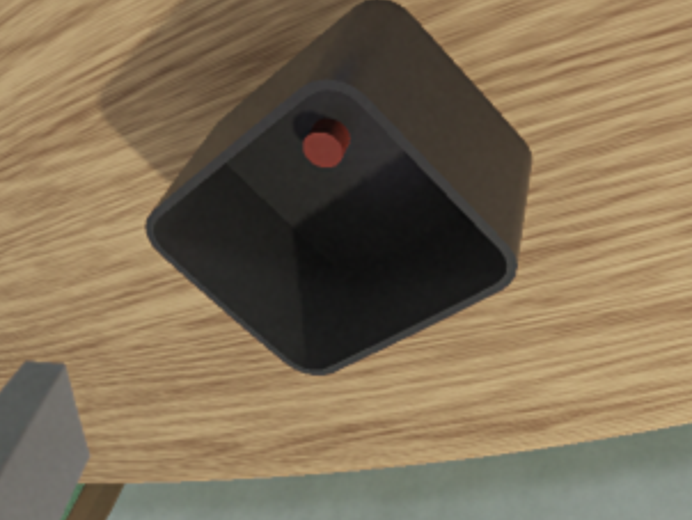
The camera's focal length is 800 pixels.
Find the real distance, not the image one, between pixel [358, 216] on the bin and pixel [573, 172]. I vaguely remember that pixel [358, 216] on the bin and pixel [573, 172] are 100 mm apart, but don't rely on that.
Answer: 106 mm
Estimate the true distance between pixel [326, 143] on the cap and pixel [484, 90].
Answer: 73 mm
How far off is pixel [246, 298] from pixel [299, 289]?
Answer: 35 mm
